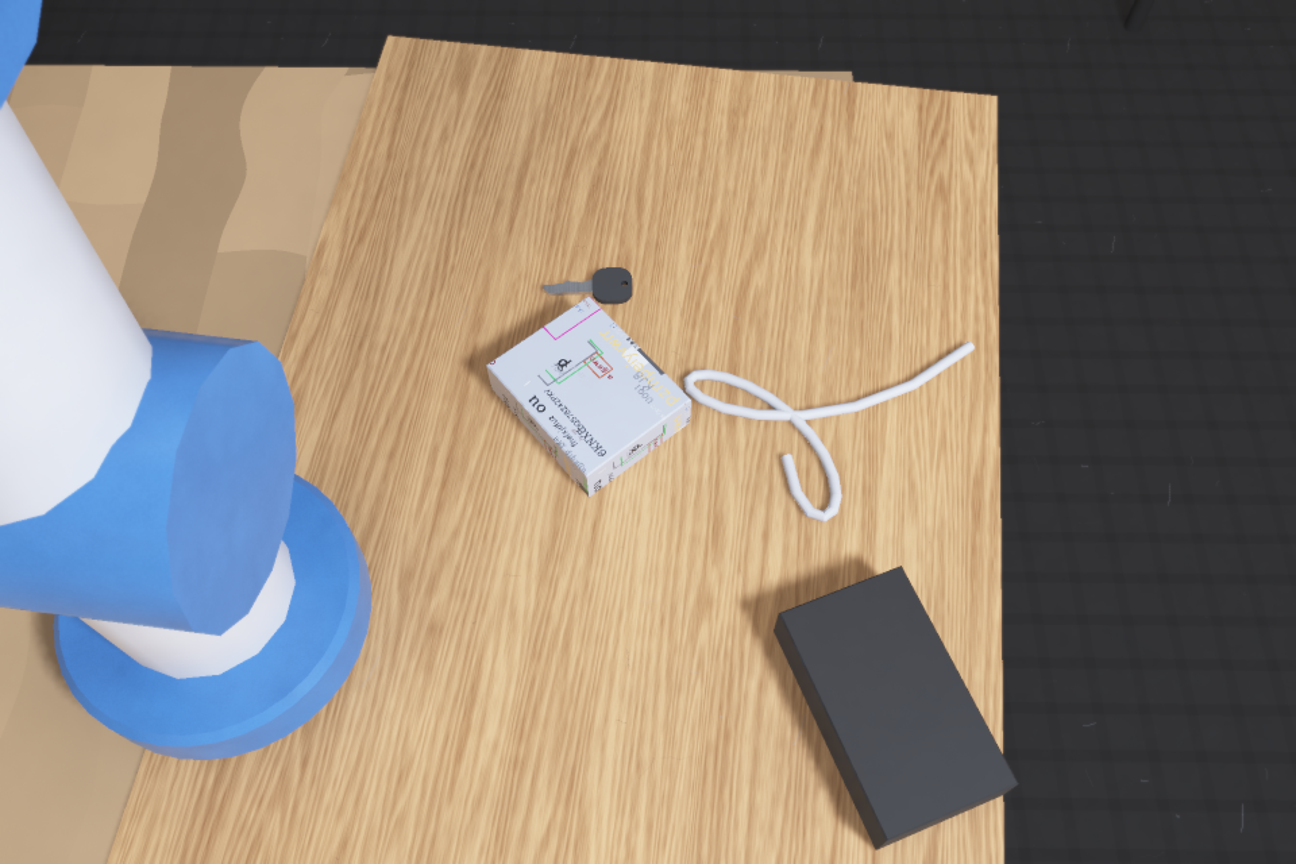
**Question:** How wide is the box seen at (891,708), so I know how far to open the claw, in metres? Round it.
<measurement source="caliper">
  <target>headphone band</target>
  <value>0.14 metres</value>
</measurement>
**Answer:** 0.07 metres or so.

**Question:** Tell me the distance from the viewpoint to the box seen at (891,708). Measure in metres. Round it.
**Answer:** The camera is 0.52 metres from the box seen at (891,708).

